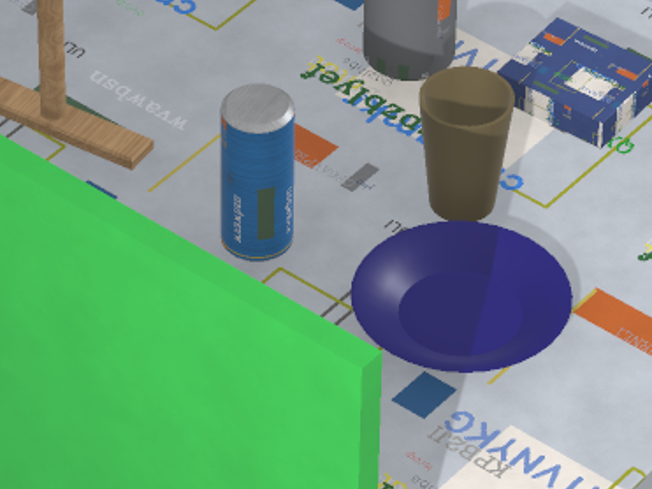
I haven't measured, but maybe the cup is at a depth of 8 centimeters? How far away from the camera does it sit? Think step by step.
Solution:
Actual size ~ 5.9 cm
Endpoints: (424, 144), (505, 144)
Apparent size = 505 - 424 = 81 px
Focal length ~ 4790 px
Depth = focal length * actual size / apparent size = 4790 * 5.9 / 81 = 348.9 cm
